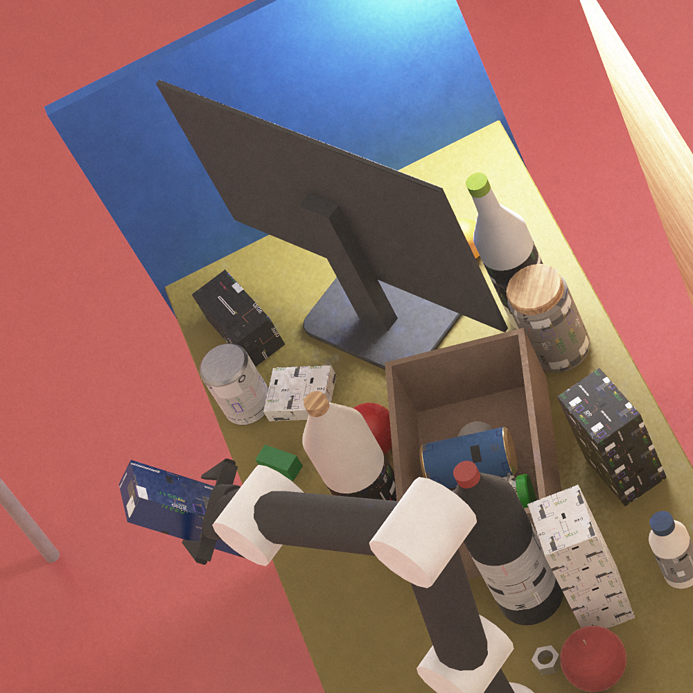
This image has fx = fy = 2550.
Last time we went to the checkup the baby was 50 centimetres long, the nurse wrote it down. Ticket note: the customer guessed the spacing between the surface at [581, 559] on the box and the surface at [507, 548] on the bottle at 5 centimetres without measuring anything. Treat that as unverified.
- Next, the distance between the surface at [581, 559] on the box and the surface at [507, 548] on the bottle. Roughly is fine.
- 10 centimetres
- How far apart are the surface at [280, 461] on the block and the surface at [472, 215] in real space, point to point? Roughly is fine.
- 49 centimetres
